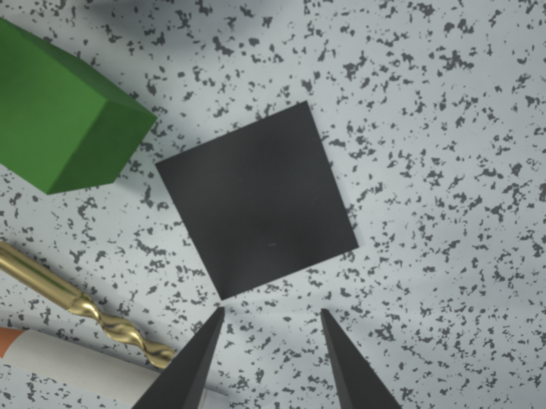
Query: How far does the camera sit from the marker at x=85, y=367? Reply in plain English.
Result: 117 millimeters, roughly.
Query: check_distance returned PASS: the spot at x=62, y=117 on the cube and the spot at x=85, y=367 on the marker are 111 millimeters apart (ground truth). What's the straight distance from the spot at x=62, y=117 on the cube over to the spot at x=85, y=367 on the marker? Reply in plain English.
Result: The answer is 111 millimeters.
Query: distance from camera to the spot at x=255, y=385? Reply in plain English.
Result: That's 135 millimeters.
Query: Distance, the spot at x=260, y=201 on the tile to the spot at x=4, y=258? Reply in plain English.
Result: I get 112 millimeters.
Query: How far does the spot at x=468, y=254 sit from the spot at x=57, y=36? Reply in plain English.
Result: 204 millimeters
